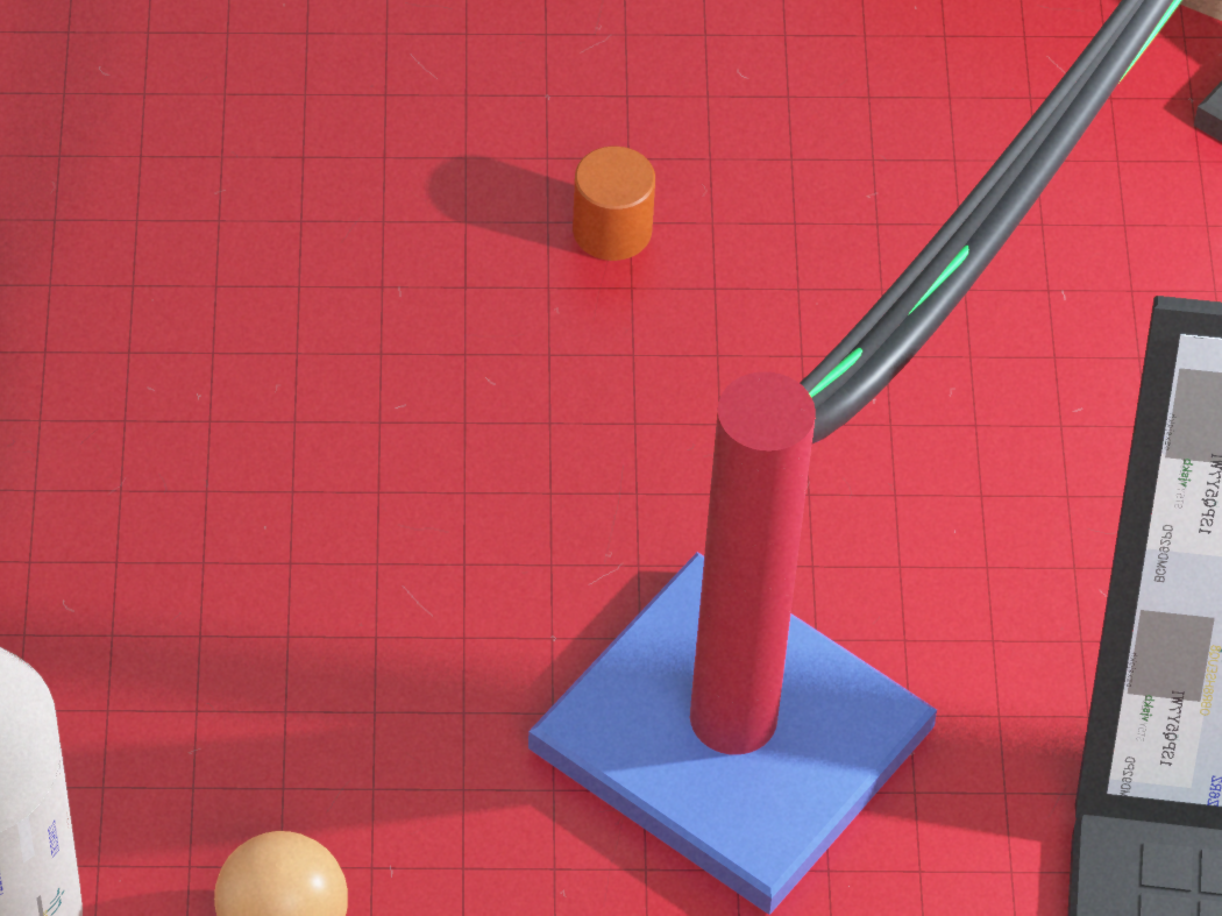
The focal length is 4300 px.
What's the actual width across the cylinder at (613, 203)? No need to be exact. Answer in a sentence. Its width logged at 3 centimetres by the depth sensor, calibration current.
In reality, the cylinder at (613, 203) is 3 centimetres wide.

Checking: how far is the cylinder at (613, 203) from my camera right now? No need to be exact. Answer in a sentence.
The camera sees the cylinder at (613, 203) at a depth of 163 centimetres.

